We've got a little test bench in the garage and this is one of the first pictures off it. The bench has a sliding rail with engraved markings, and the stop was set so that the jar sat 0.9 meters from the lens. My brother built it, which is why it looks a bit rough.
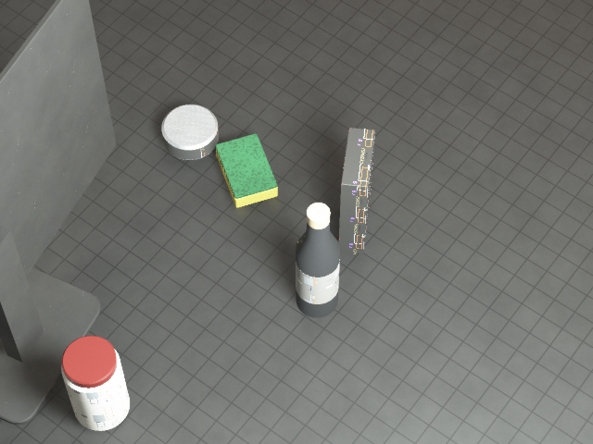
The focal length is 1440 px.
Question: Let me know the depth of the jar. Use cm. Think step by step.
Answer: Distance from the camera ≈ 90.0 cm (your figure)
There's nothing to calculate: the depth is 90.0 cm.
